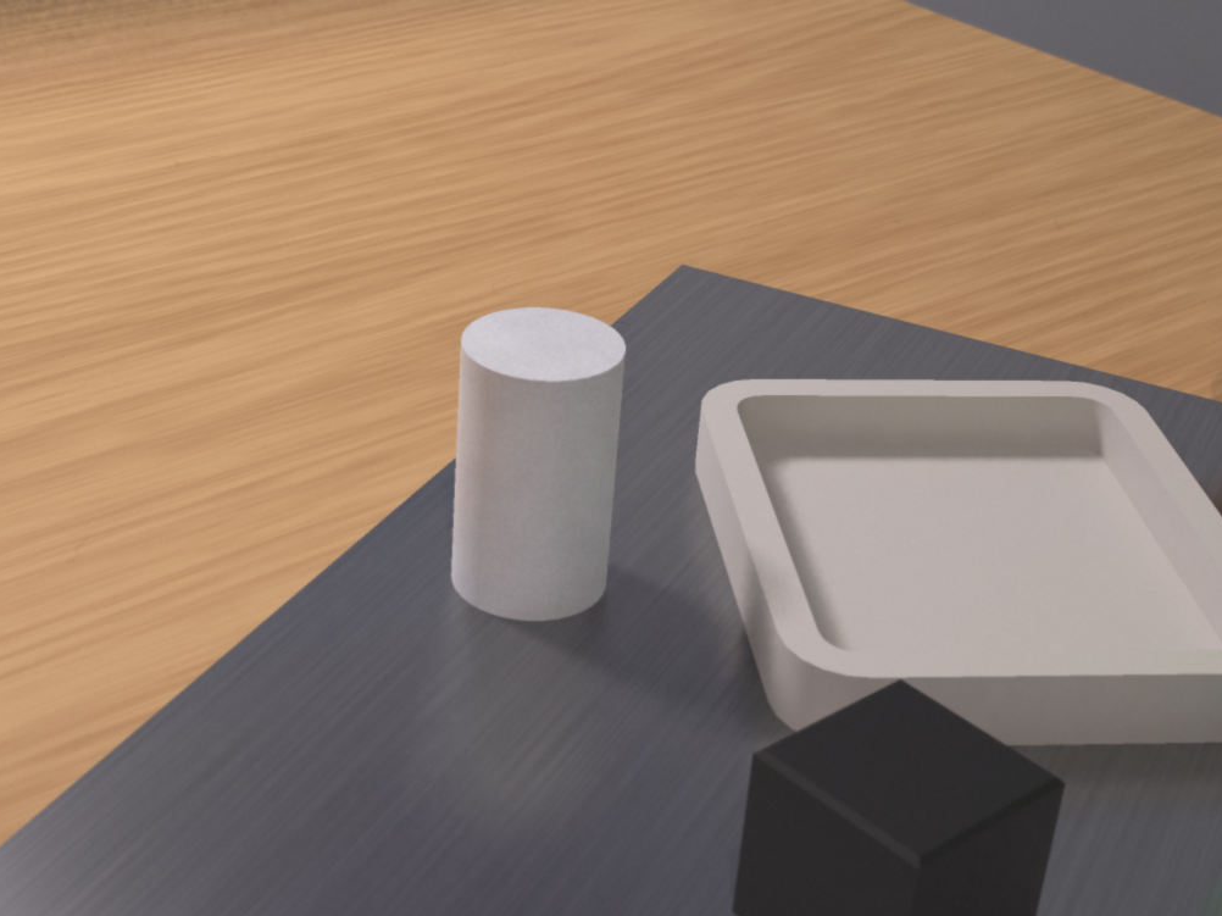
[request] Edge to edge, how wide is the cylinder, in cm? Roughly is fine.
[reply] My estimate is 3 cm.
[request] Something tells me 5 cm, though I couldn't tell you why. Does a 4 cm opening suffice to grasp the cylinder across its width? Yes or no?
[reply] yes
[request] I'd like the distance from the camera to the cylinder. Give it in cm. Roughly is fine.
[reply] That's 38 cm.
